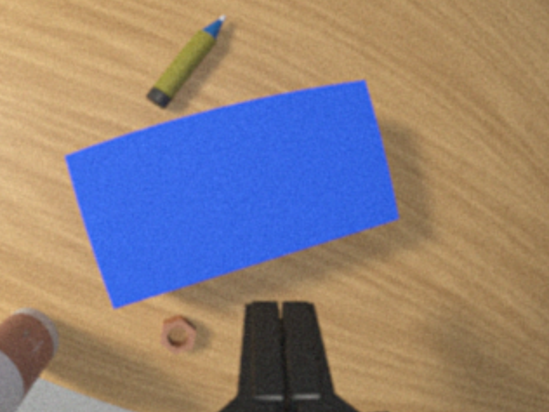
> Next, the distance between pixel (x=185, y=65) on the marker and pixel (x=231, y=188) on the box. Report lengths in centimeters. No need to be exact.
11 centimetres
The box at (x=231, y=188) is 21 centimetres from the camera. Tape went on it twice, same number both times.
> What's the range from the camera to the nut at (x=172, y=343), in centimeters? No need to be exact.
27 centimetres
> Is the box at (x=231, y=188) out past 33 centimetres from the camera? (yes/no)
no
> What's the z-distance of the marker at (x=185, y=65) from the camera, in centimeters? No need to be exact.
25 centimetres
